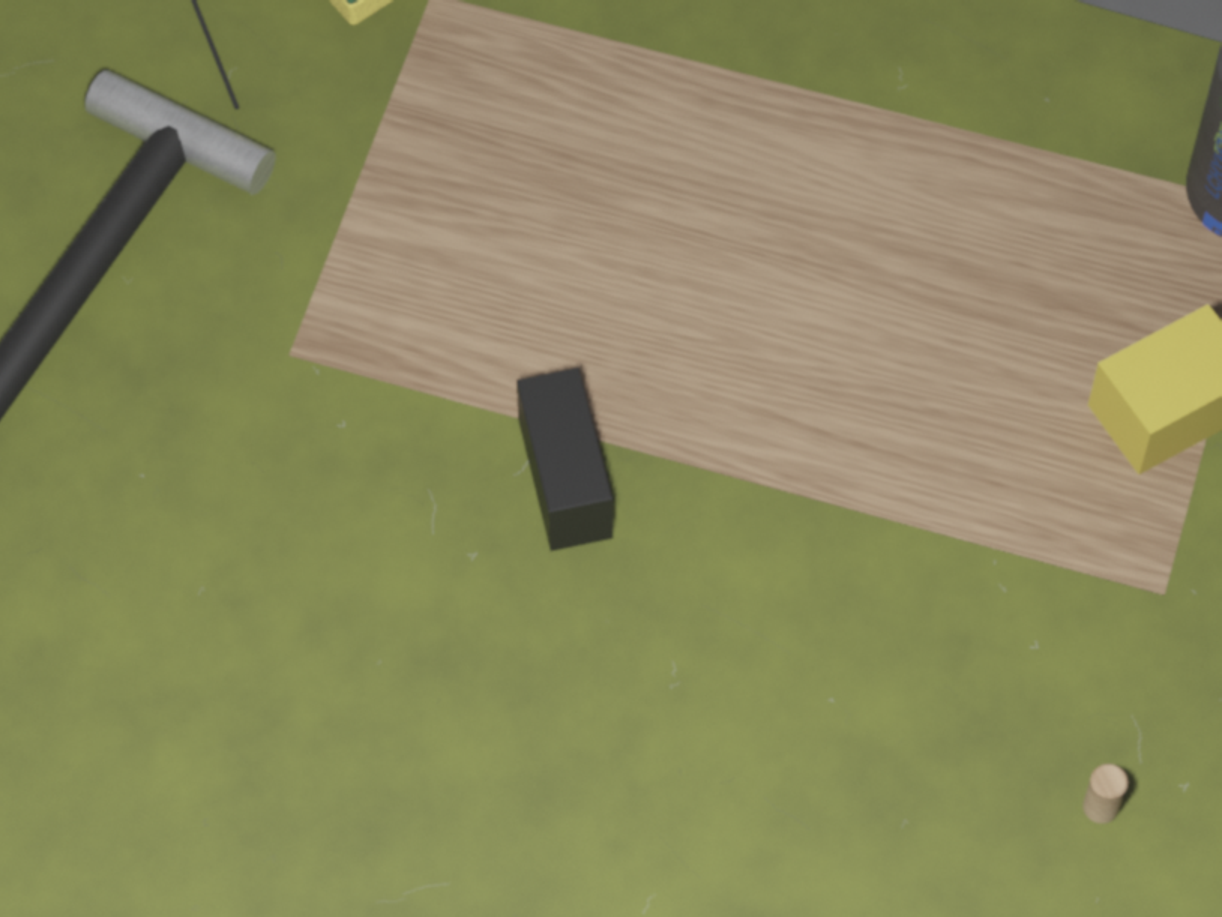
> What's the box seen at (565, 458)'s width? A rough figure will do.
about 4 cm
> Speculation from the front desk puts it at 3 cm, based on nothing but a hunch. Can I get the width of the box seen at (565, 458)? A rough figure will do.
about 4 cm
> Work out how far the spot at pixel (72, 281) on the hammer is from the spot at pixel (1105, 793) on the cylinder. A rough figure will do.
about 62 cm
